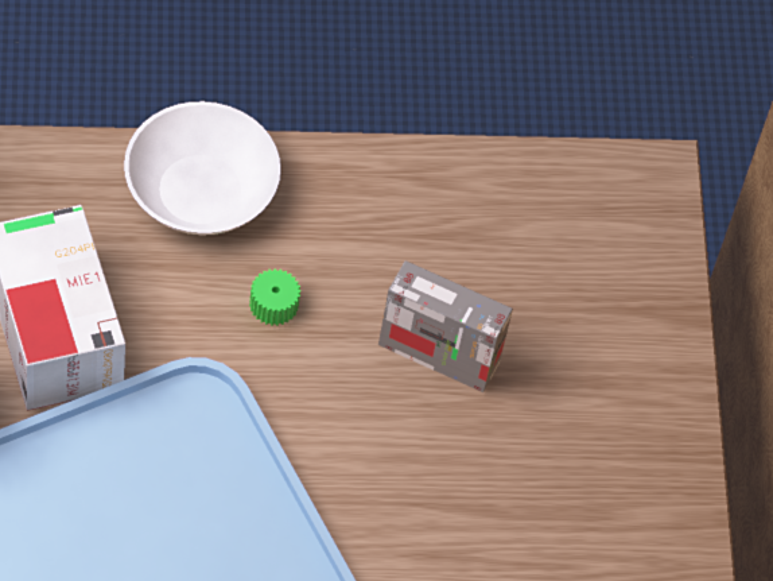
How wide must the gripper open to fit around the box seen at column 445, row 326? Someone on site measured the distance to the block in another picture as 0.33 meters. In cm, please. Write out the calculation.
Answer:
Depth ≈ 236.0 cm
Edges: (386, 300), (501, 352)
Size in pixels = √((501 - 386)² + (352 - 300)²) = 126 px
Focal length ≈ 3220 px
Actual size = depth · size in pixels / focal length = 236.0 · 126 / 3220 = 9.2 cm
